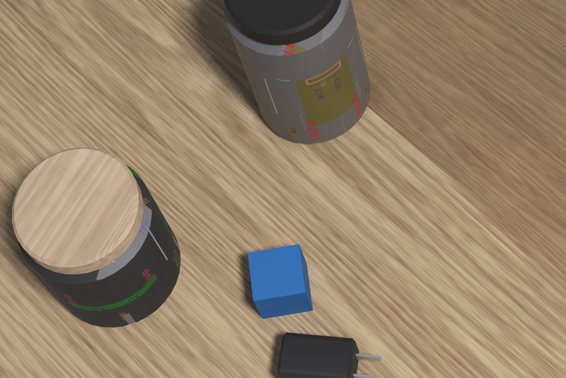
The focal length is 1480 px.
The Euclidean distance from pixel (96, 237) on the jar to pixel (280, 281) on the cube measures 12 cm.
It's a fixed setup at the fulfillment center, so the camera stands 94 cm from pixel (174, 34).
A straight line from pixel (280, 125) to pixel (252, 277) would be 10 cm long.
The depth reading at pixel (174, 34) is 94 cm.
